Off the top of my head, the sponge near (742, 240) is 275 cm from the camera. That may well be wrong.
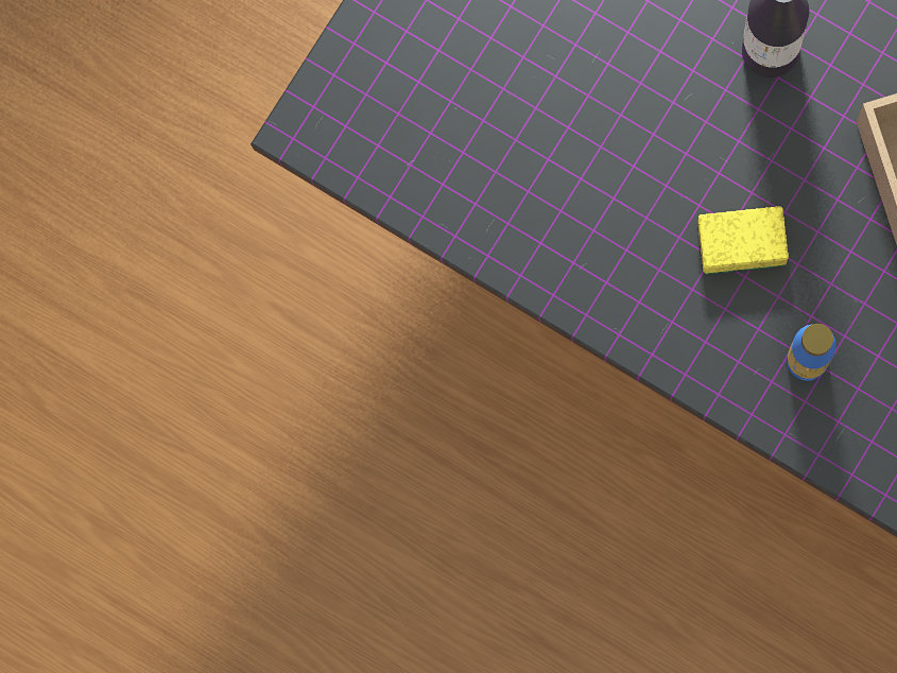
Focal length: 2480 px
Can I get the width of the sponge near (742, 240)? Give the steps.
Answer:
Depth ~ 251.7 cm
Edges: (739, 210), (746, 269)
Apparent size = sqrt((746 - 739)**2 + (269 - 210)**2) = 59 px
True size = depth * apparent size / focal length = 251.7 * 59 / 2480 = 6.0 cm
